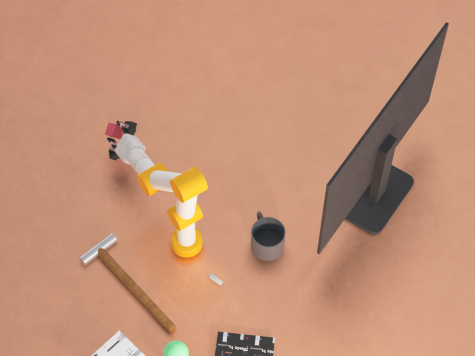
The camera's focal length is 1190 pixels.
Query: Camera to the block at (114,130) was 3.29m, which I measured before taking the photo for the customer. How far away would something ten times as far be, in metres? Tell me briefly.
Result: That comes to 32.9m.
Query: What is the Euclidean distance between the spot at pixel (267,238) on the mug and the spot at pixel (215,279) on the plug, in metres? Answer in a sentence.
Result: The vector from the spot at pixel (267,238) on the mug to the spot at pixel (215,279) on the plug has a length of 0.19m.
